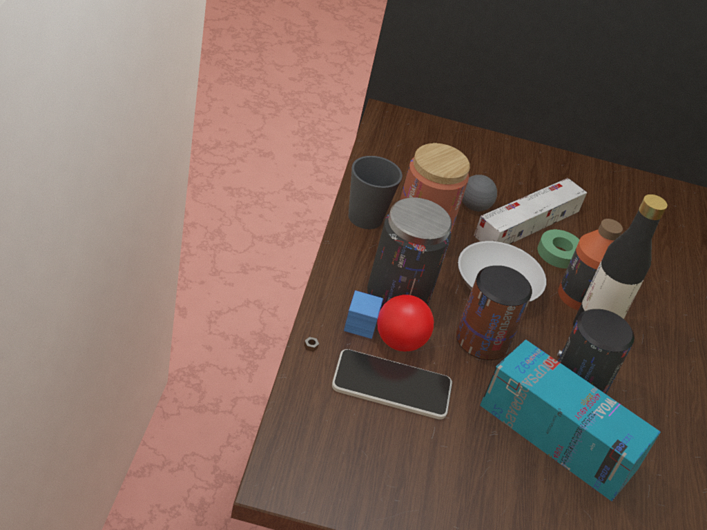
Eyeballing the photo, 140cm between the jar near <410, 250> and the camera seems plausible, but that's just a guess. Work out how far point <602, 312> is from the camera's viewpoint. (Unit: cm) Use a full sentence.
The camera is separated from point <602, 312> by 131.4cm.
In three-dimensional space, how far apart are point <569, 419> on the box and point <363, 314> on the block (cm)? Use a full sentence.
As the crow flies, point <569, 419> on the box to point <363, 314> on the block is 29.2cm.
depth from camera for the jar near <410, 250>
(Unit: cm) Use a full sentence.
The camera is separated from the jar near <410, 250> by 131.7cm.
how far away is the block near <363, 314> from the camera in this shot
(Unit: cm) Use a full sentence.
The camera depth at the block near <363, 314> is 133.4cm.
